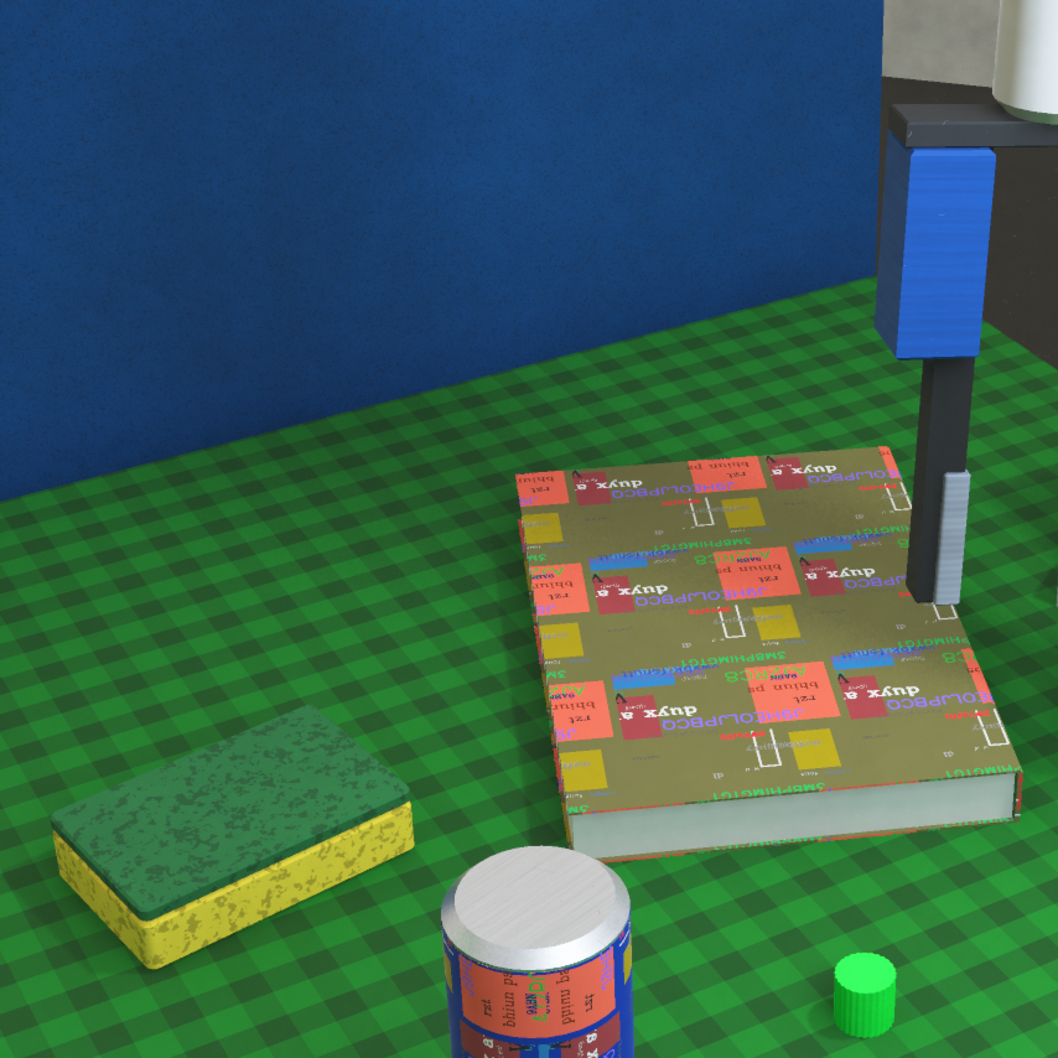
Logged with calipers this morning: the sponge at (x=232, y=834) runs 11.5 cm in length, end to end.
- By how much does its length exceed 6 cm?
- 5.5 cm
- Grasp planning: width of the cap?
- Approx. 2 cm
